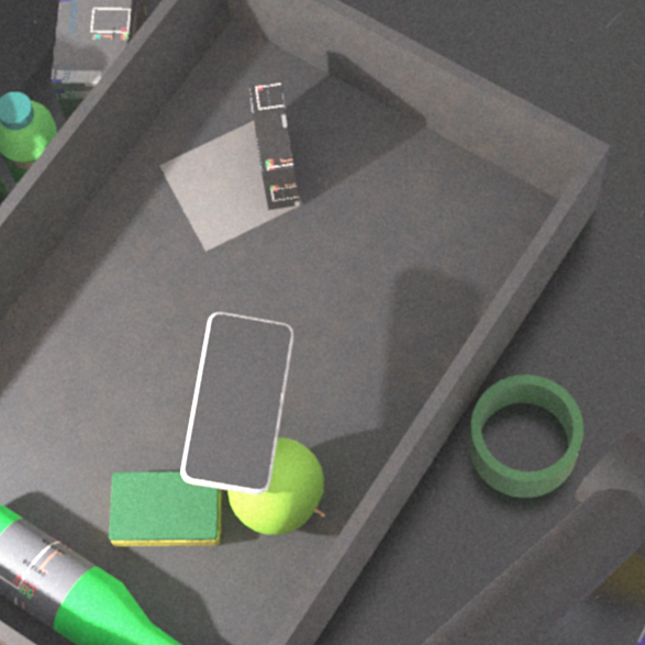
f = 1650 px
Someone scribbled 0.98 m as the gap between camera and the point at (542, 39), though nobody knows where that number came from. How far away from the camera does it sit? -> 1.55 m
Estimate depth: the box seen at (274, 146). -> 1.42 m
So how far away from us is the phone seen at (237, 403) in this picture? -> 1.33 m
